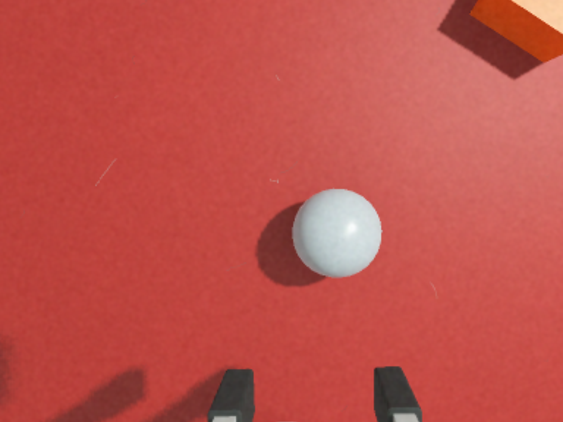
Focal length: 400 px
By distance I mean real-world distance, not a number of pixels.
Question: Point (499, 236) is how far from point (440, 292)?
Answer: 44 mm

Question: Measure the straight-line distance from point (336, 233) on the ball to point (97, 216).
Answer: 131 mm

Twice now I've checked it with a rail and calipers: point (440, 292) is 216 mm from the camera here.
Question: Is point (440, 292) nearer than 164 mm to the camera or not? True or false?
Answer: false

